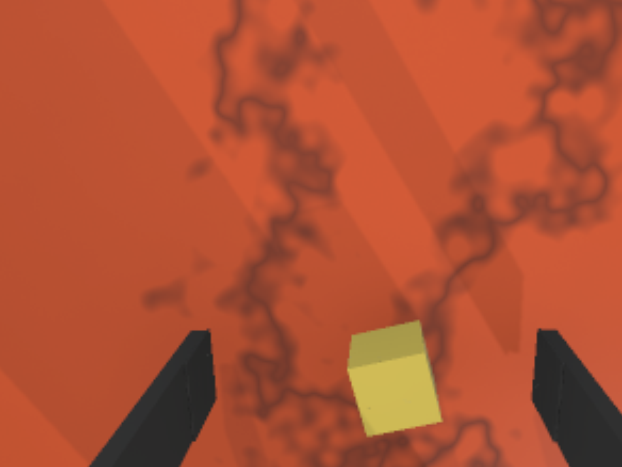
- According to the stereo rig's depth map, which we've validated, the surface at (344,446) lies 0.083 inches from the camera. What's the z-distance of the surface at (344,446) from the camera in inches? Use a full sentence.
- I think there's been a mix-up: it looks like 6 inches, not 0.083 inches.
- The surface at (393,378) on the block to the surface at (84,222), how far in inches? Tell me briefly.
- My estimate is 3.6 inches.
